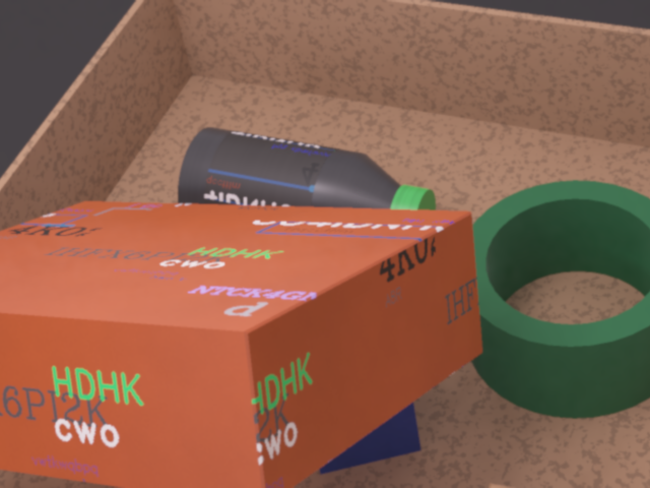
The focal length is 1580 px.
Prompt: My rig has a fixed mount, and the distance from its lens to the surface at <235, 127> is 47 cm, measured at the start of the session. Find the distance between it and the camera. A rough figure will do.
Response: 47 cm

